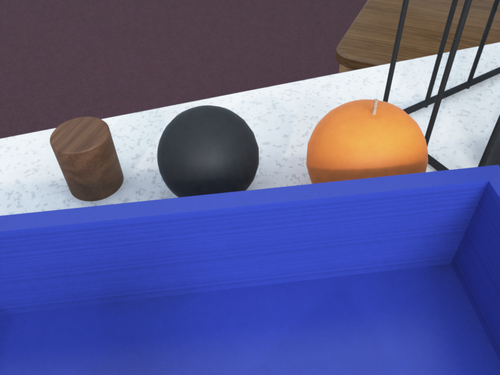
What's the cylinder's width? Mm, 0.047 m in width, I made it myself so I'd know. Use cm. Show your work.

Actual size ≈ 4.7 cm (as stated)
Answer: 4.7 cm
